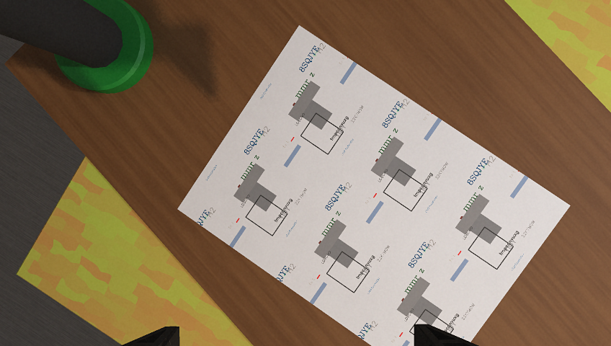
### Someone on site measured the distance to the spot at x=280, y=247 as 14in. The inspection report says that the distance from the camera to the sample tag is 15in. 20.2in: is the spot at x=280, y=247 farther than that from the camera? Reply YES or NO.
NO

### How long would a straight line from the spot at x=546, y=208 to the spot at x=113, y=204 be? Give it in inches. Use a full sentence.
Between the spot at x=546, y=208 and the spot at x=113, y=204, the distance is 14.9in.

